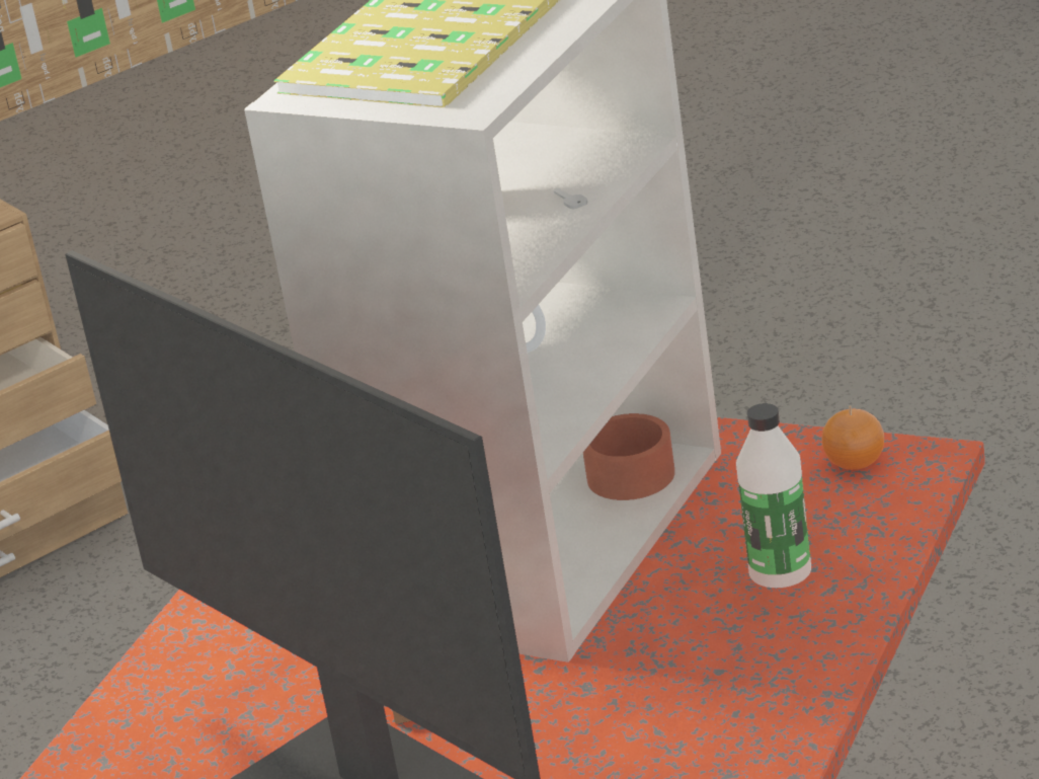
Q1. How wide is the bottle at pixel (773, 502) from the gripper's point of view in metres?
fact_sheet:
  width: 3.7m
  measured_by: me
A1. I think there's been a mix-up: it looks like 0.06m, not 3.7m.

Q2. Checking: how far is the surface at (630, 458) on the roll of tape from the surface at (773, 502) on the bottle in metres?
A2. 0.22m

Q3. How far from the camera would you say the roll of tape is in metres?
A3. 2.85m

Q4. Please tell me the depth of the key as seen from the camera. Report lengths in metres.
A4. 2.66m

